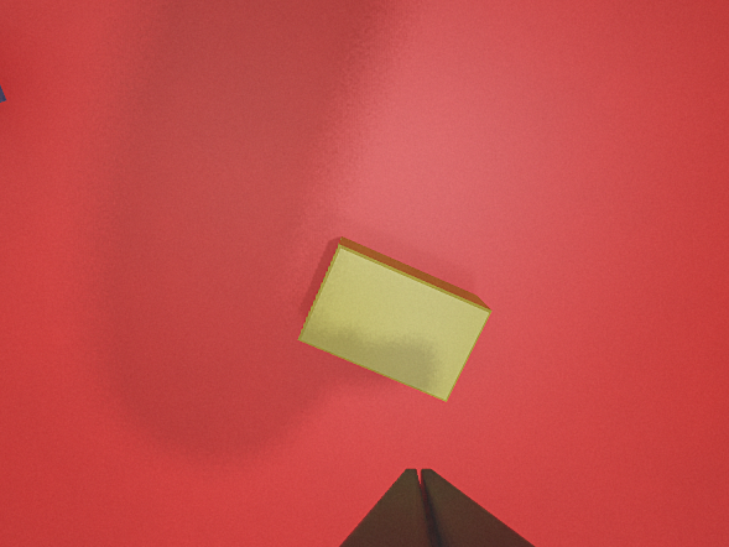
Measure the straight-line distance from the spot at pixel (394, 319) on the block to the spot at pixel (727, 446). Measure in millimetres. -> 208
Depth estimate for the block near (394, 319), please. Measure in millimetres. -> 231
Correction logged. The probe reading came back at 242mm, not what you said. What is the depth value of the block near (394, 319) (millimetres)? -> 242
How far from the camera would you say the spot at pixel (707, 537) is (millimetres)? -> 306
